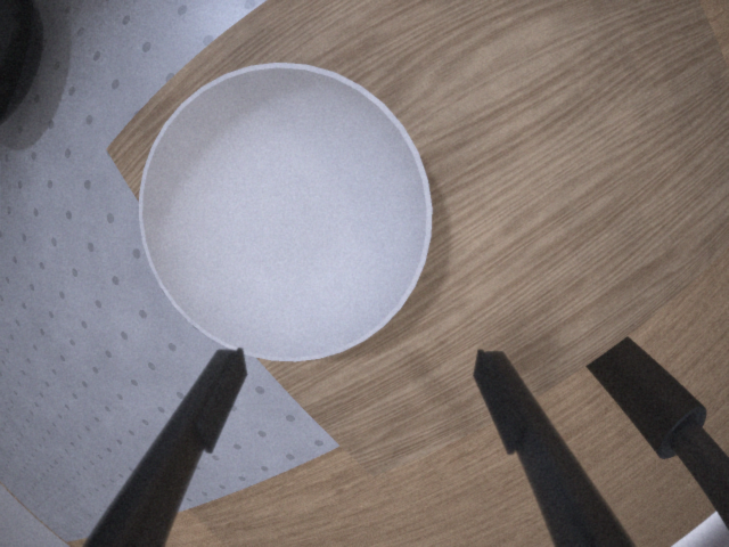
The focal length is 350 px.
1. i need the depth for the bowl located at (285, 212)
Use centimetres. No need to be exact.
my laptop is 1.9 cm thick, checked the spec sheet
Close to 23 cm.
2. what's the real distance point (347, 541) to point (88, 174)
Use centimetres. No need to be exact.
183 cm
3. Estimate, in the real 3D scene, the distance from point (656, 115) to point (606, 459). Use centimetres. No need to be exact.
About 167 cm.
